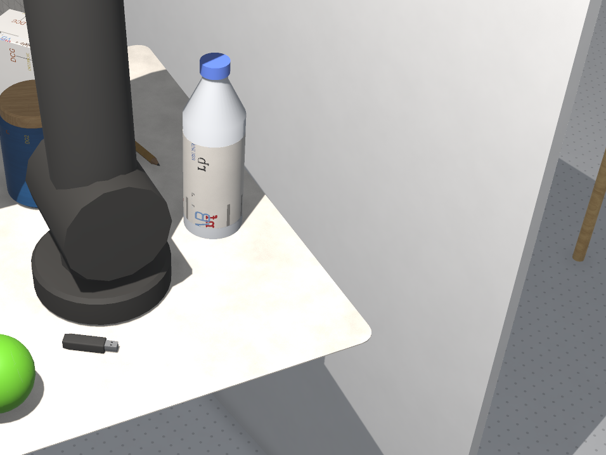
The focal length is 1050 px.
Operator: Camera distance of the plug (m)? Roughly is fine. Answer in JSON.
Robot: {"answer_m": 1}
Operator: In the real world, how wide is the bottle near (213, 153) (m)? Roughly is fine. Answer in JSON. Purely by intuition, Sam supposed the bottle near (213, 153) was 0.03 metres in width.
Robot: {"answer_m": 0.06}
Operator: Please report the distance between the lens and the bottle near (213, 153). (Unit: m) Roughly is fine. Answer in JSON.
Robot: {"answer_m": 1.06}
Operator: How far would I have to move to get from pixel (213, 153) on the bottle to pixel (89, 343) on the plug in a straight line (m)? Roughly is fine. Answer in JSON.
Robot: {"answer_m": 0.23}
